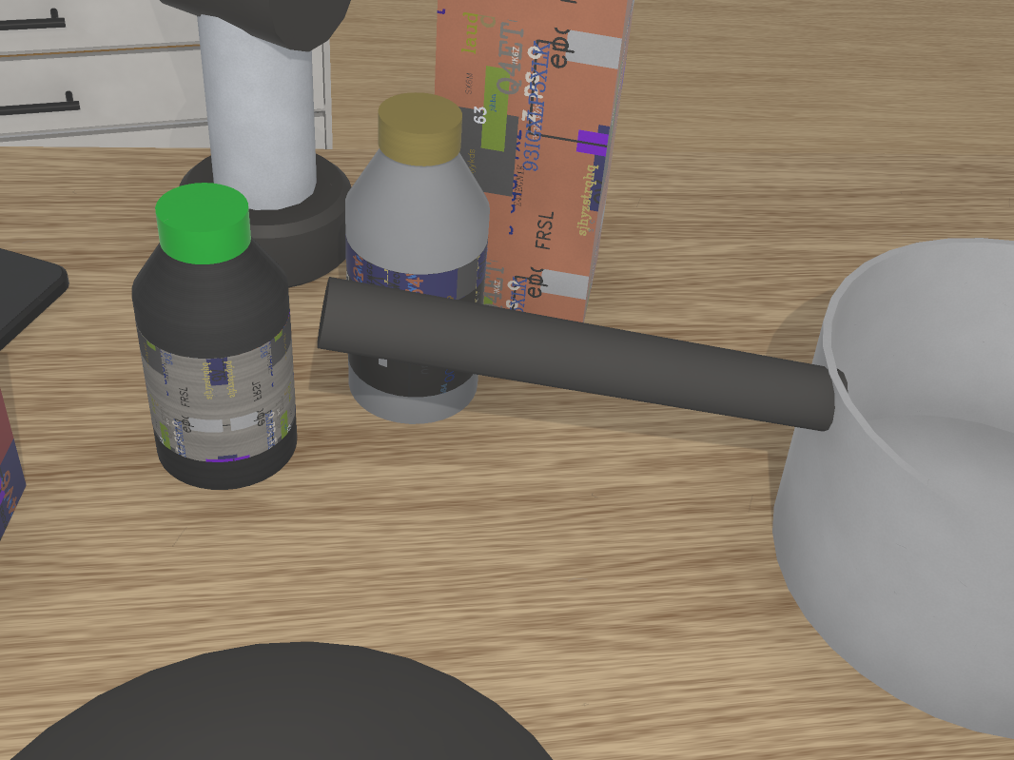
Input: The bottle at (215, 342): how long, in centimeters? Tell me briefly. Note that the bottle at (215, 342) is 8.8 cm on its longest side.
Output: The longest visible dimension of the bottle at (215, 342) is 8.8 cm.
